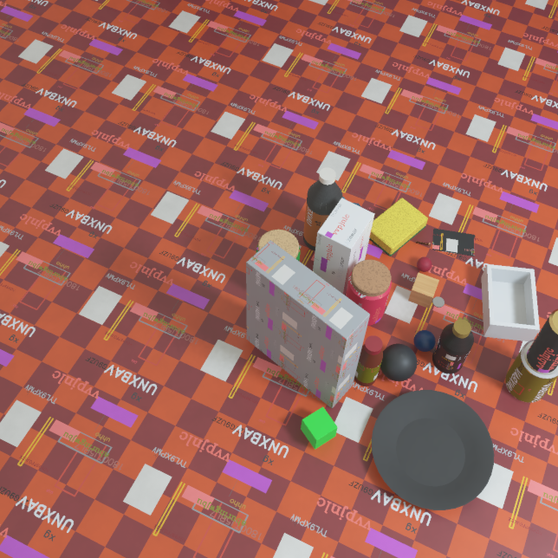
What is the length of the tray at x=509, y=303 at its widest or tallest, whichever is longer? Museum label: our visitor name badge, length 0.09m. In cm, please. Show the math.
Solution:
Distance from the camera ≈ 150.9 cm
Opposite edges: (508, 267), (511, 339)
Size in pixels = √((511 - 508)² + (339 - 267)²) = 72 px
Focal length ≈ 800 px
True size = distance from the camera · size in pixels / focal length = 150.9 · 72 / 800 = 13.6 cm
